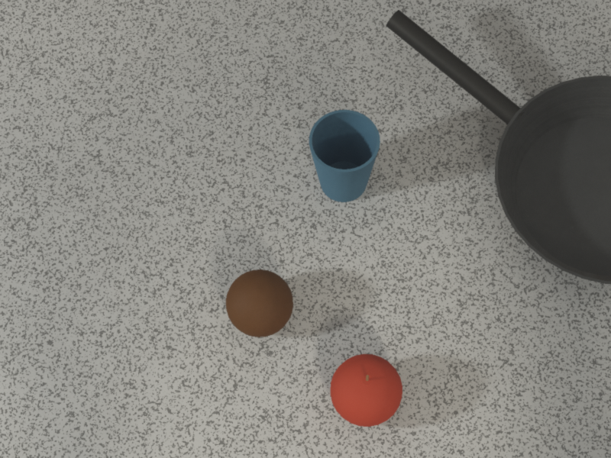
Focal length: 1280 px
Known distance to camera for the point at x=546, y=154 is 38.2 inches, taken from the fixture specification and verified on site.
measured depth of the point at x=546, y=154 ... 38.2 inches
